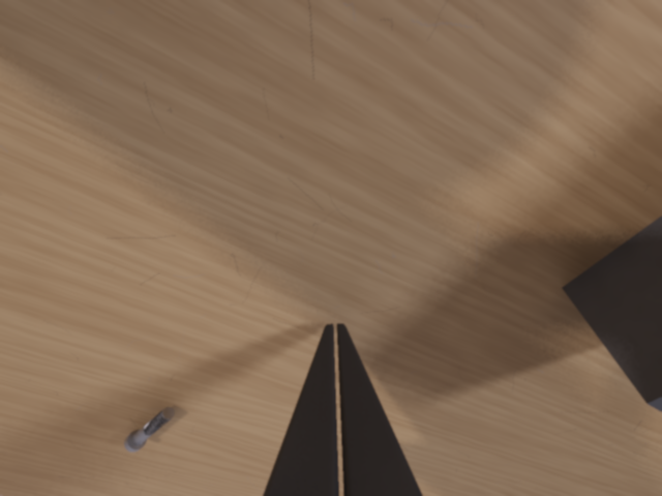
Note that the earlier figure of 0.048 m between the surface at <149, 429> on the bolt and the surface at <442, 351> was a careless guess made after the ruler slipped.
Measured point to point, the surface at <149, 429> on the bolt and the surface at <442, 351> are 0.139 m apart.
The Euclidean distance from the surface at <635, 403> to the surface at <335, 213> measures 0.164 m.
